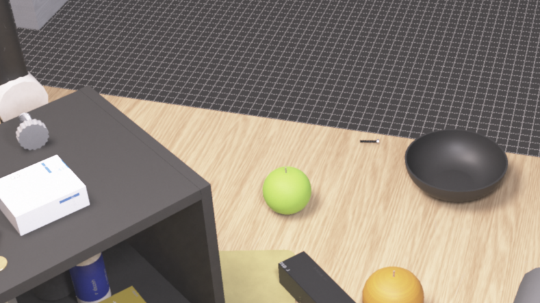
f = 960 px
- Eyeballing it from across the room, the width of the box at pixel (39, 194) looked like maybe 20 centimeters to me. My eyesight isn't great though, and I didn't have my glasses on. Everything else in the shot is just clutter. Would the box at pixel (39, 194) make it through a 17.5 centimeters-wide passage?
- yes
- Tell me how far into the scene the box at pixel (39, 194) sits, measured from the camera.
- 108.8 centimeters
